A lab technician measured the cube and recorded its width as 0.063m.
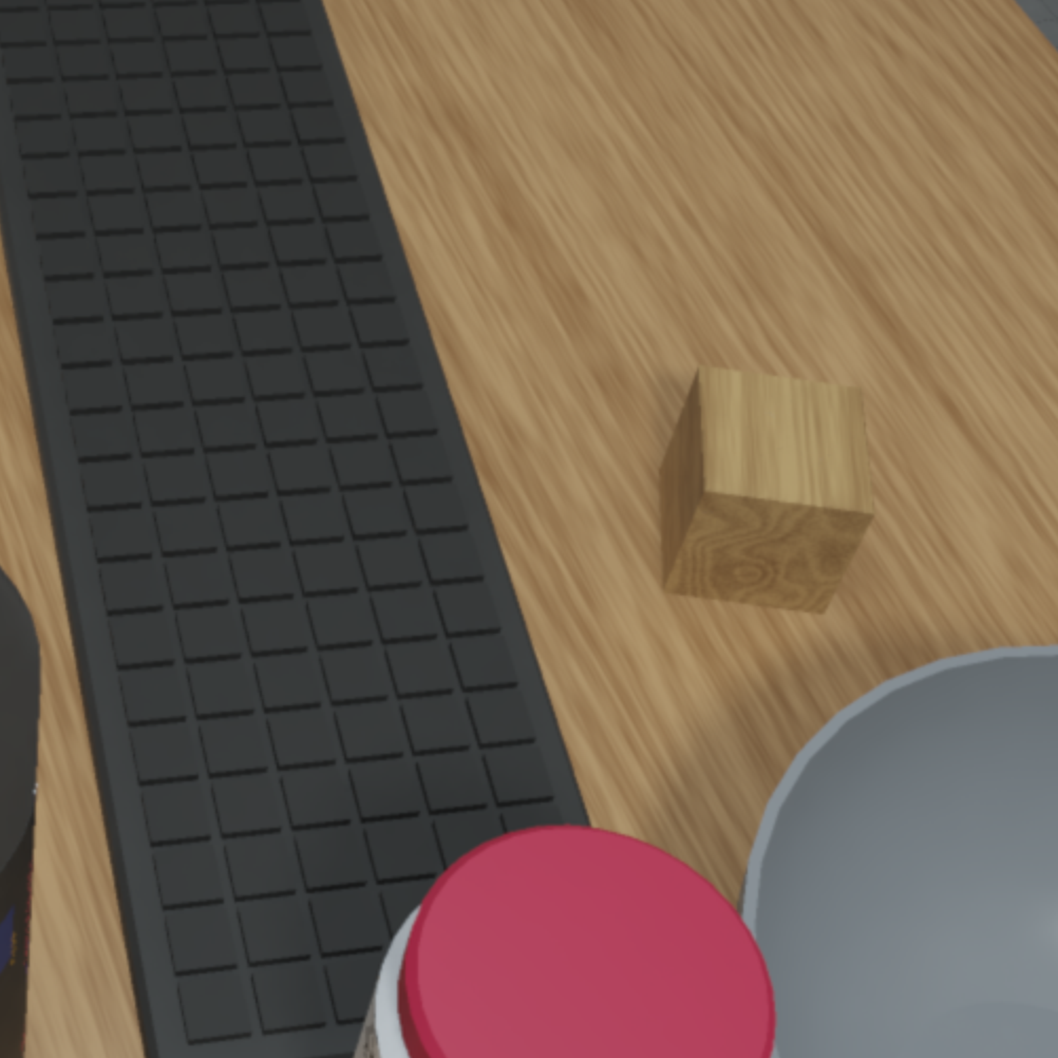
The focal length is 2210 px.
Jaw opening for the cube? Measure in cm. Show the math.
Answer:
Real span = 6.3 cm (your figure)
No estimate is needed, so the answer is 6.3 cm.
